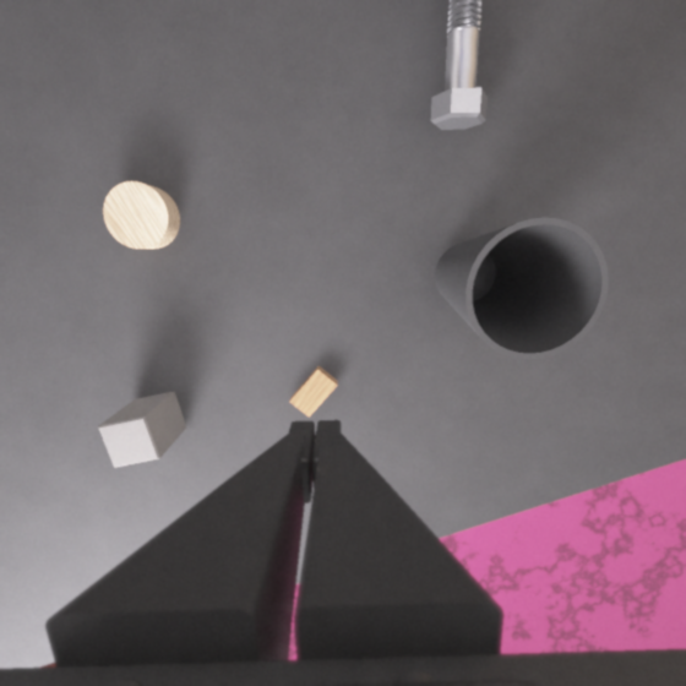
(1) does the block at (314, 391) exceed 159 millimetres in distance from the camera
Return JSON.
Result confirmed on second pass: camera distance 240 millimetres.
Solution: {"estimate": true}
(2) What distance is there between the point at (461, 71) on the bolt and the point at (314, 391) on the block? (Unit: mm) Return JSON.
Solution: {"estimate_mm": 182}
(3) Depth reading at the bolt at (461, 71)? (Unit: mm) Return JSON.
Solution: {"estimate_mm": 189}
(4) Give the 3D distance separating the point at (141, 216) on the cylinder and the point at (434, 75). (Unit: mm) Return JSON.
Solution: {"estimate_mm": 170}
